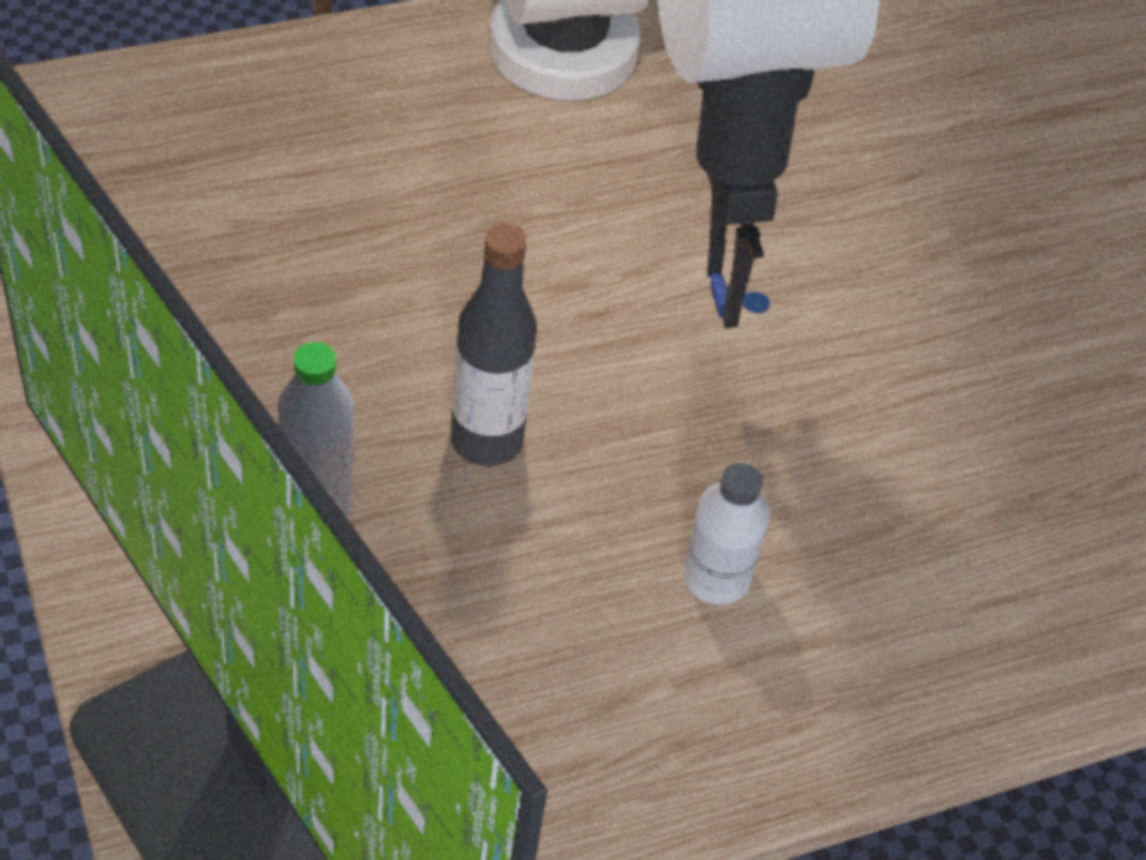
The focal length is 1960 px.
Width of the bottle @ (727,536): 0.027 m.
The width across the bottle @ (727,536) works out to 0.027 m.
